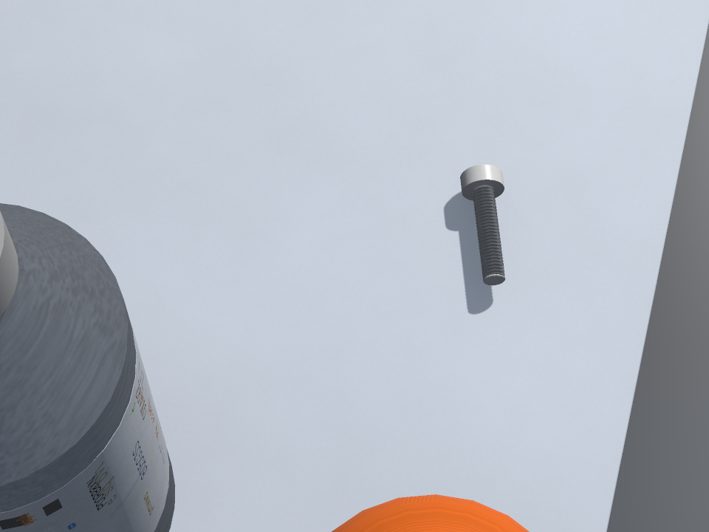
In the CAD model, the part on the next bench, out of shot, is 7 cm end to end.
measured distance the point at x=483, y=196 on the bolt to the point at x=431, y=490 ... 8 cm
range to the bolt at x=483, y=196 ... 42.3 cm
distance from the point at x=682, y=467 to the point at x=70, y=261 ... 17 cm
